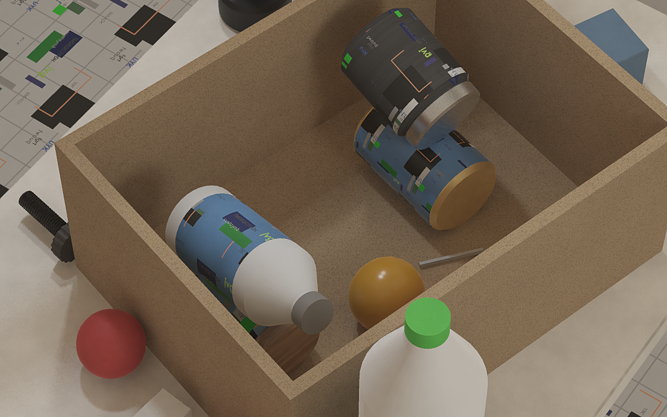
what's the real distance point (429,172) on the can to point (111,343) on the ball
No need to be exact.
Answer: 30 cm
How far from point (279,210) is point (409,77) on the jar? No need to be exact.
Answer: 19 cm
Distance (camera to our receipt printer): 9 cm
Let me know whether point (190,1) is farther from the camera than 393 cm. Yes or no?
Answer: no
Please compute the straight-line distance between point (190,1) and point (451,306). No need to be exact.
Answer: 150 cm
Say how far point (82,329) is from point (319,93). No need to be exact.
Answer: 31 cm
